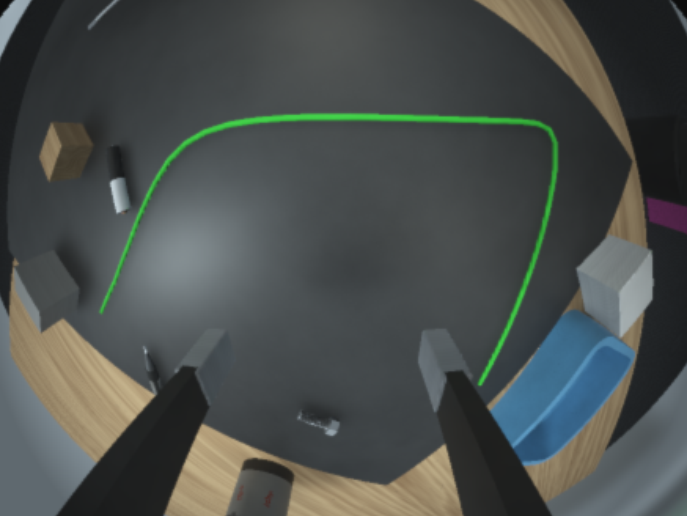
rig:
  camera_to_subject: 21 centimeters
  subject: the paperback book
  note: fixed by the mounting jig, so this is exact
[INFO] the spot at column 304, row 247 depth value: 13 centimeters.
